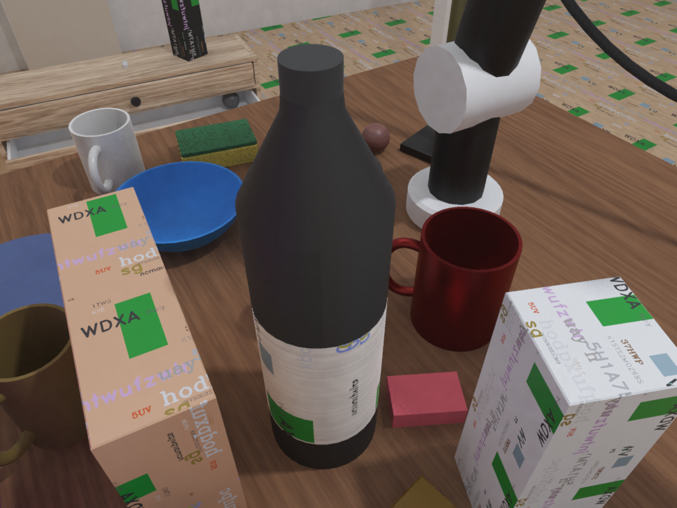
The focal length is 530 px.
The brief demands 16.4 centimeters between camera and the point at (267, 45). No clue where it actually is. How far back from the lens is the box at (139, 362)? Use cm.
28.7 centimeters
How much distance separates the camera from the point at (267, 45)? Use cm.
279.4 centimeters
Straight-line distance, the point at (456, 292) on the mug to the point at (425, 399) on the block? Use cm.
9.3 centimeters
